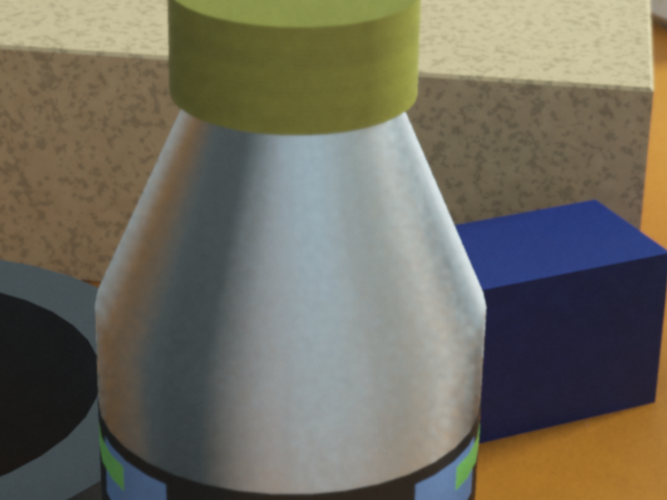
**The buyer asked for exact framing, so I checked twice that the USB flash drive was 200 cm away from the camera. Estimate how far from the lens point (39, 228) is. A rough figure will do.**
45 cm

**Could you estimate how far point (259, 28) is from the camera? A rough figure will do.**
21 cm

